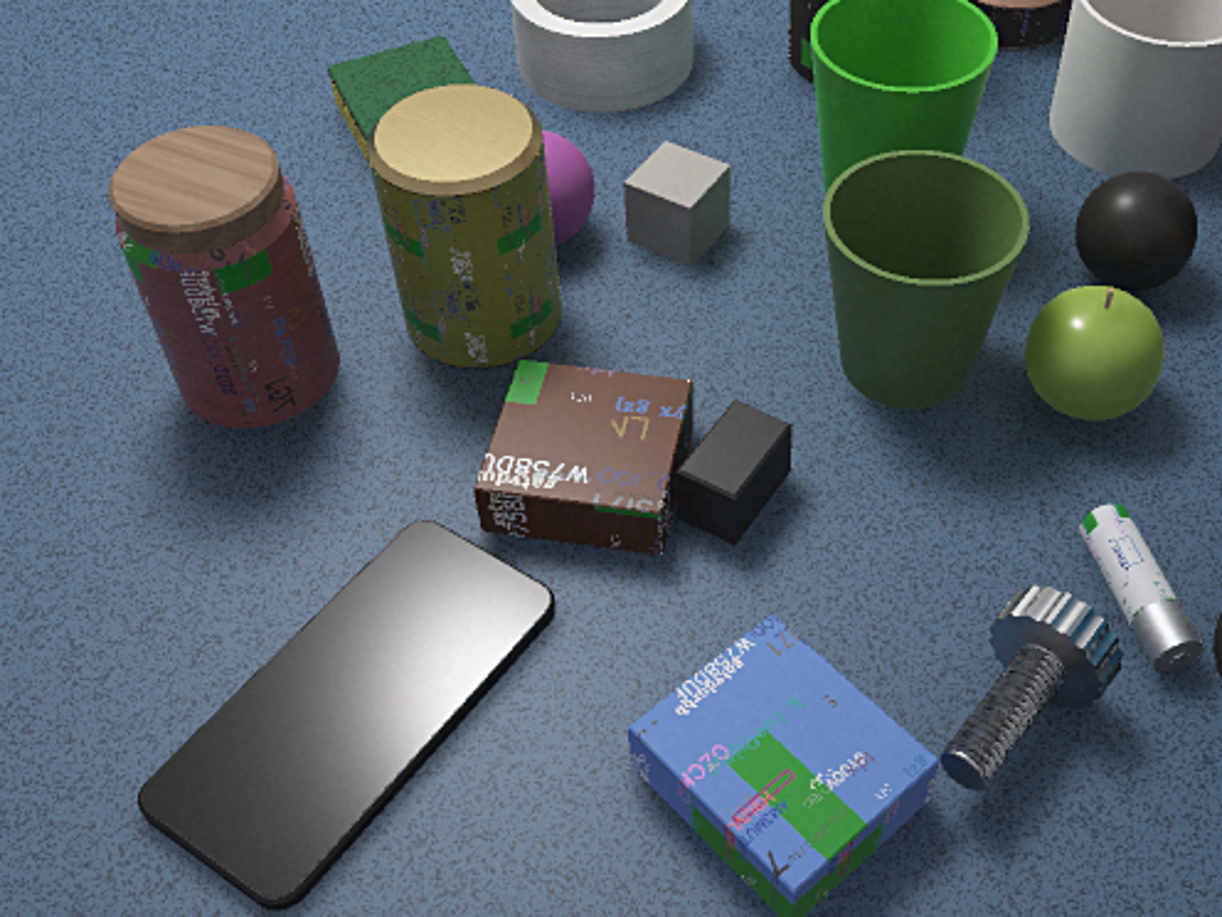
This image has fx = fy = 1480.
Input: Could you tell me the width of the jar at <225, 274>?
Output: 2.7 in.
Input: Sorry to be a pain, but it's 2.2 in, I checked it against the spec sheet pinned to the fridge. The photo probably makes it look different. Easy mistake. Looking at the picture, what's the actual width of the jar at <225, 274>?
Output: 2.2 in.
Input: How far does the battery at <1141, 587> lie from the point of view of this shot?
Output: 18.7 in.
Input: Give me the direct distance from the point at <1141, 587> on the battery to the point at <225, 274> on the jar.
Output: 12.3 in.
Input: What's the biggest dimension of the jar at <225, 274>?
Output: 4.1 in.
